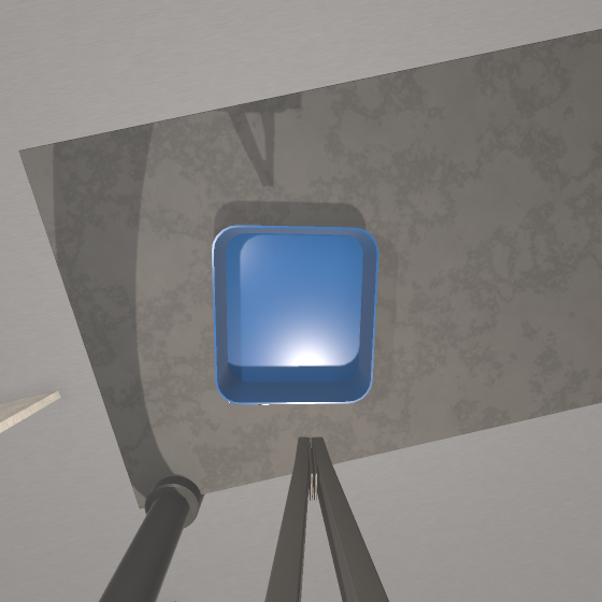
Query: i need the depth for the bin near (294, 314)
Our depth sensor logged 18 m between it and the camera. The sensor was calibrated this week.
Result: That 18 m doesn't fit this picture. I'd estimate 17.8 inches.
